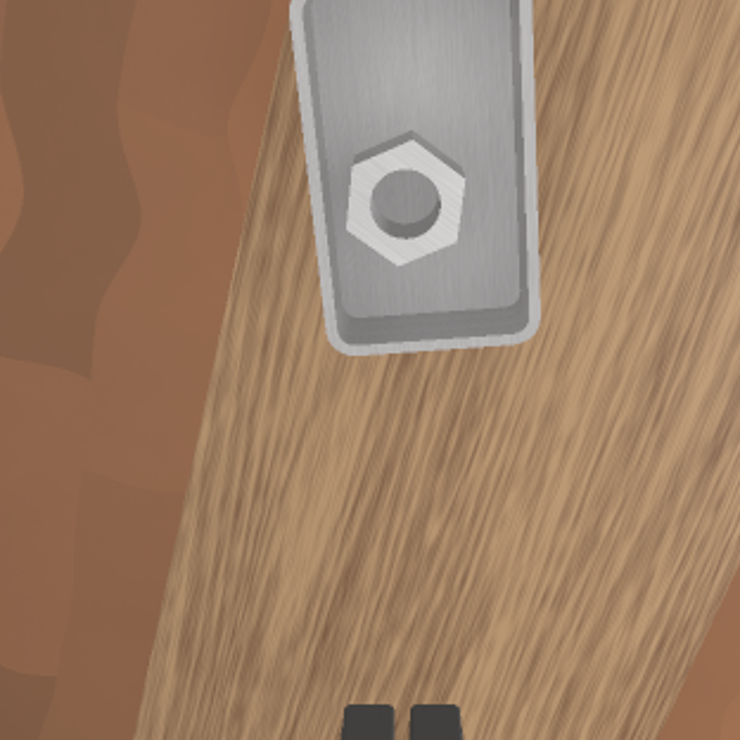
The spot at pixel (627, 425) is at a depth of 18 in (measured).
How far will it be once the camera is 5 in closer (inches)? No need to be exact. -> 13
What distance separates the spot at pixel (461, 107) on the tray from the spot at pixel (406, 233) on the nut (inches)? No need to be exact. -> 2
